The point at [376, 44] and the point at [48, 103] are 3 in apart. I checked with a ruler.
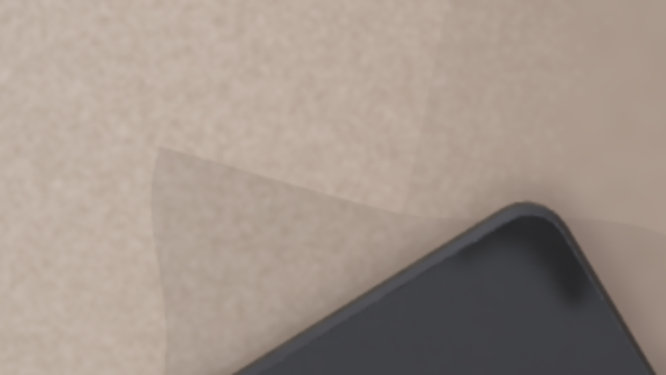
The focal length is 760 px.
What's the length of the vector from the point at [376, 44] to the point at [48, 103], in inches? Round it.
3 in
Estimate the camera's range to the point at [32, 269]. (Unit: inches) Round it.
It's 8 in away.
